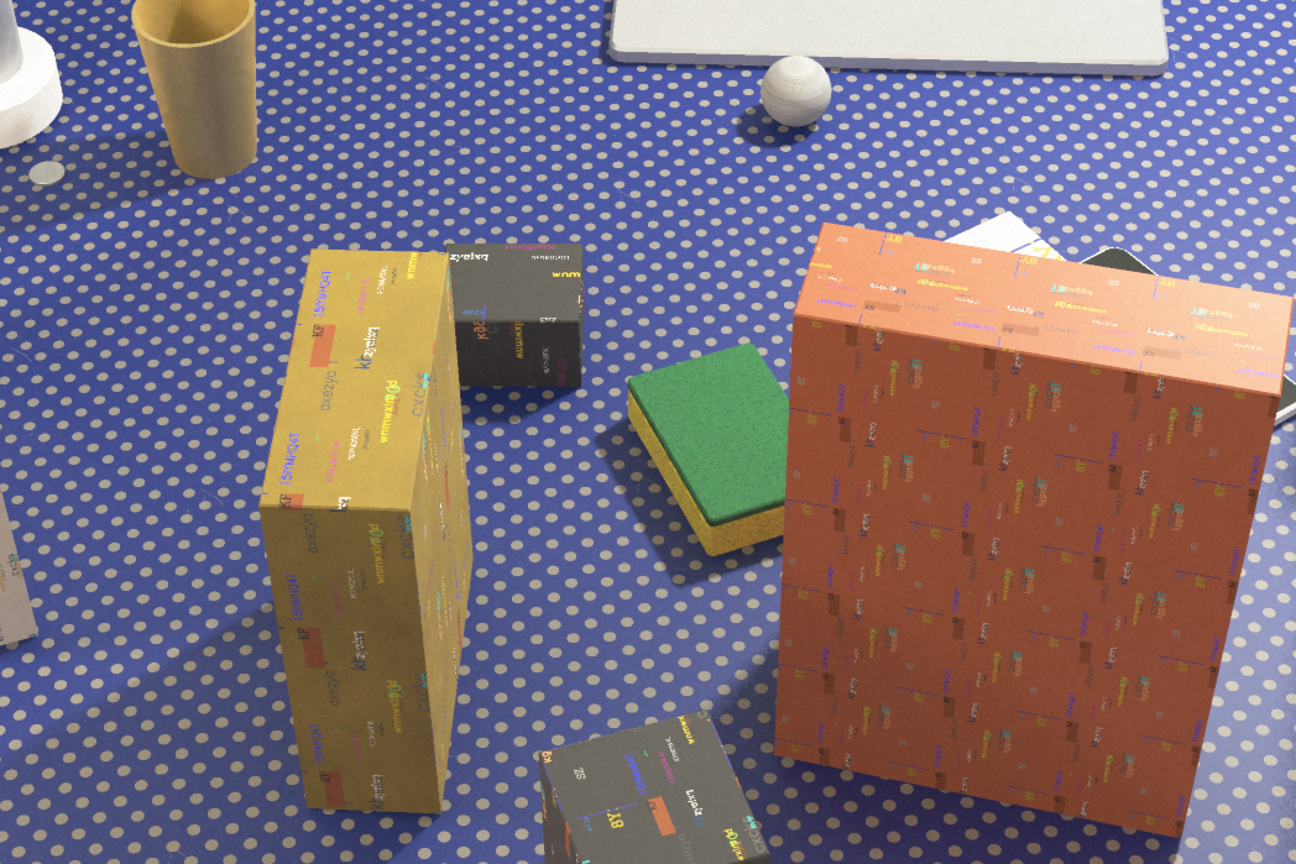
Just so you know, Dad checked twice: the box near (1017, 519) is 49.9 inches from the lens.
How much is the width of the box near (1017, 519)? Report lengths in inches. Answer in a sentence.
Width-wise, the box near (1017, 519) comes in at 8.4 inches.
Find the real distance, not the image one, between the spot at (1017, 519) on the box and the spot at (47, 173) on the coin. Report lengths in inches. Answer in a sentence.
From the spot at (1017, 519) on the box to the spot at (47, 173) on the coin it is 31.5 inches.
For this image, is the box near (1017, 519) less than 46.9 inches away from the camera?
No.
